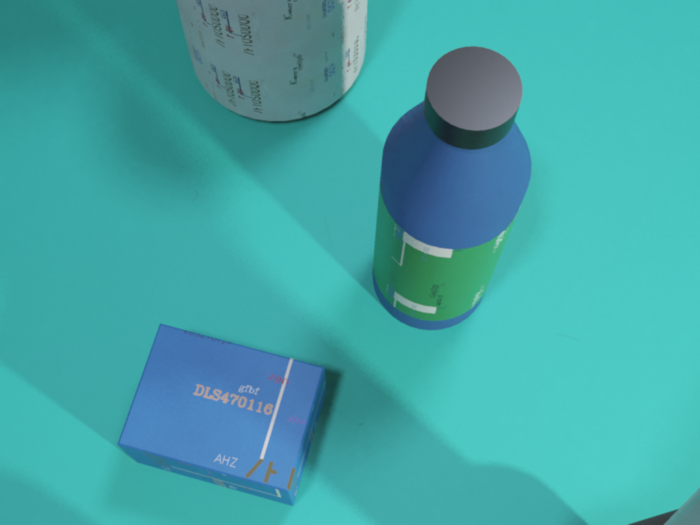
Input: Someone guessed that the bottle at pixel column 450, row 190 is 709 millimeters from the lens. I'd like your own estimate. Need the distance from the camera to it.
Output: About 345 millimeters
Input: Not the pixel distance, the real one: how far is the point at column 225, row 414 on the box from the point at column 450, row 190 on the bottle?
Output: About 138 millimeters
